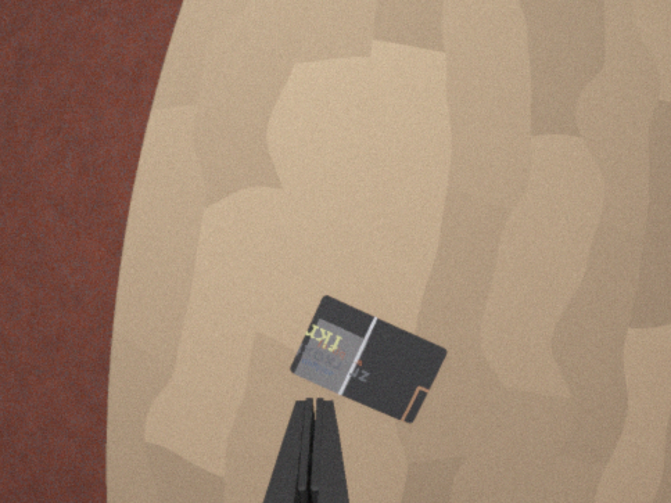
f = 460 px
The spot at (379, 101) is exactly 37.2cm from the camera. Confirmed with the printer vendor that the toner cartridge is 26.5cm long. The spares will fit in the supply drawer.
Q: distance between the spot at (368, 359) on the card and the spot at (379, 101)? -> 21.5cm
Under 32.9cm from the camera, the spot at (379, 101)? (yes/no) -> no
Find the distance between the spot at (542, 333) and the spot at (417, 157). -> 18.4cm
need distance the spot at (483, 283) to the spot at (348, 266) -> 11.2cm
